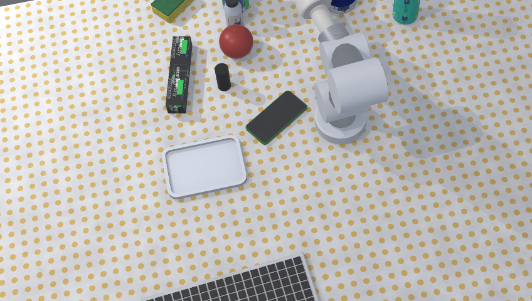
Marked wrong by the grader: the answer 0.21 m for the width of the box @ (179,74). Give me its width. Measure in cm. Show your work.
Depth ≈ 213.8 cm
Endpoints: (169, 73), (189, 75)
Span in pixels = √((189 − 169)² + (75 − 73)²) = 20 px
Focal length ≈ 900 px
Physical span = depth × span in pixels / focal length = 213.8 × 20 / 900 = 4.8 cm
